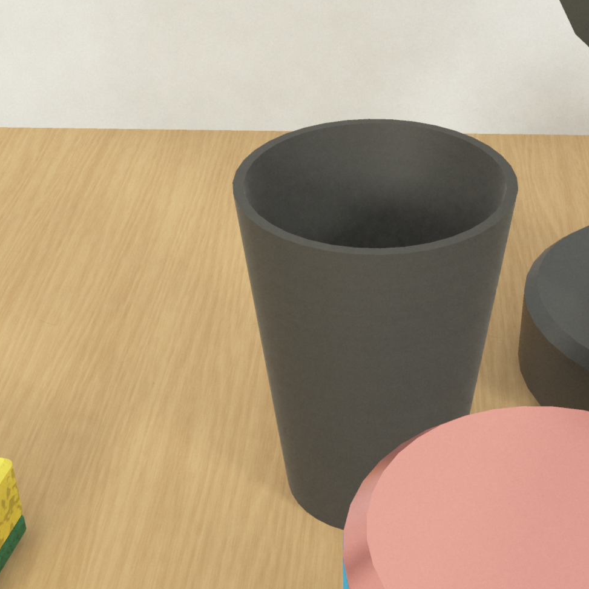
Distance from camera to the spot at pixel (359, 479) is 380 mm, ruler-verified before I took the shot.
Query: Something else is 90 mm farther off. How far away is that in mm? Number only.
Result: 470
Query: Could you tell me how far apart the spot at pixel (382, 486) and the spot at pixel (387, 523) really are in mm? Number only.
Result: 11
